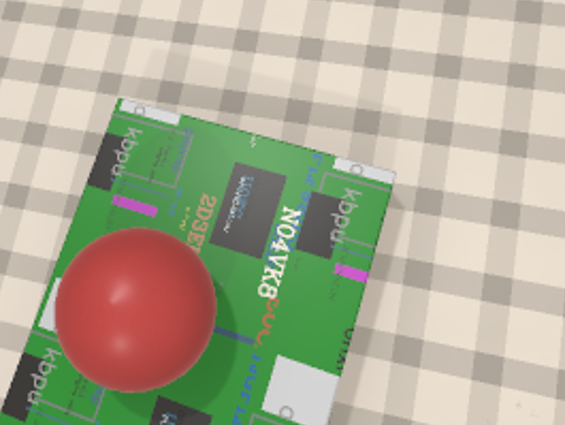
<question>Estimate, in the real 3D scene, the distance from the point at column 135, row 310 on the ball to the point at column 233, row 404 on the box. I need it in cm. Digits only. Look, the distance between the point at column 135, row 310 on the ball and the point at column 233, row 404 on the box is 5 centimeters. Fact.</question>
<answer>5</answer>
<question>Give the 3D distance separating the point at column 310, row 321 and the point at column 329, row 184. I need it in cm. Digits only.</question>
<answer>3.9</answer>
